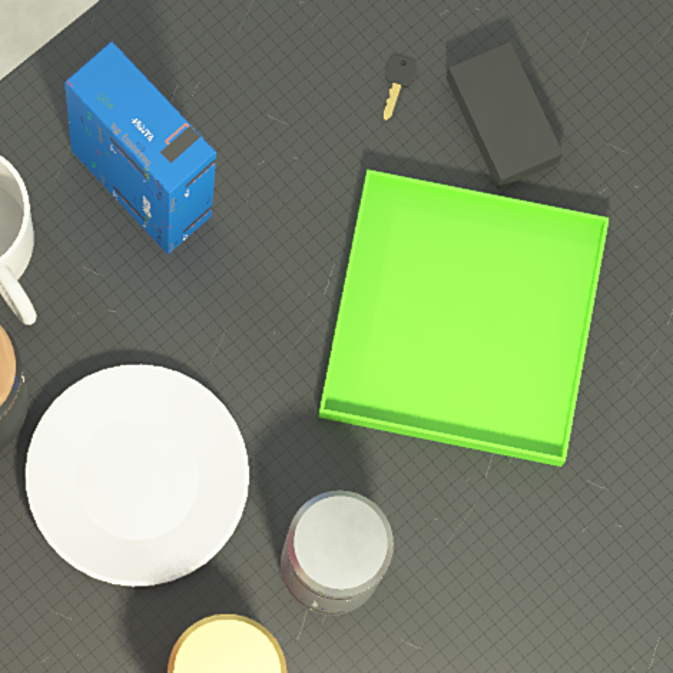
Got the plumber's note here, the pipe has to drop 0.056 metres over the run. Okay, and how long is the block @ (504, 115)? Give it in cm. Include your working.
Distance ≈ 224.6 cm
Endpoints: (477, 56), (531, 173)
Span in the image = √((531 − 477)² + (173 − 56)²) = 129 px
Focal length ≈ 3360 px
Physical span = distance × span in the image / focal length = 224.6 × 129 / 3360 = 8.6 cm
